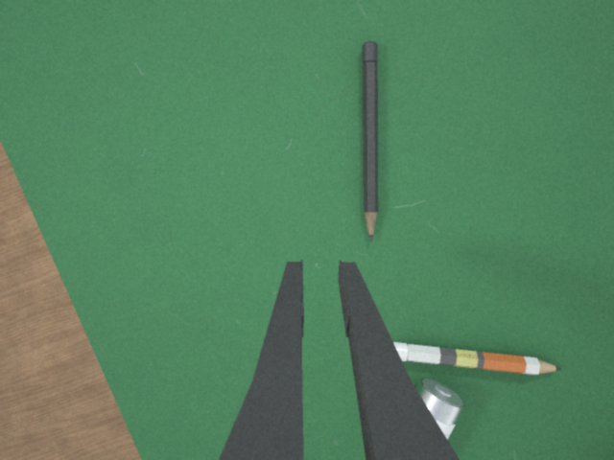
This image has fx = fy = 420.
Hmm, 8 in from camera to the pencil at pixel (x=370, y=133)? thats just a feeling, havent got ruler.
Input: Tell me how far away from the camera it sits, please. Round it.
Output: 9 in from the camera.
